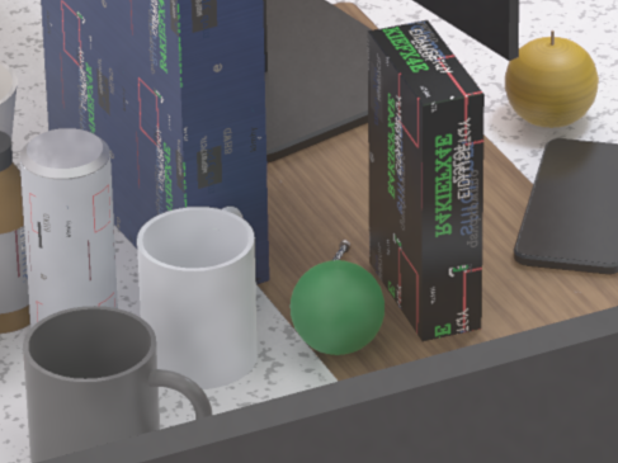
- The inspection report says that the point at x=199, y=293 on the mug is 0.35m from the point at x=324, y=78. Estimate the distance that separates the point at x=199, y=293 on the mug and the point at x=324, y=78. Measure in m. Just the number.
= 0.35
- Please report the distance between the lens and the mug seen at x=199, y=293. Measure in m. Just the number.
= 2.28
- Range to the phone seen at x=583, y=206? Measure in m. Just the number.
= 2.46
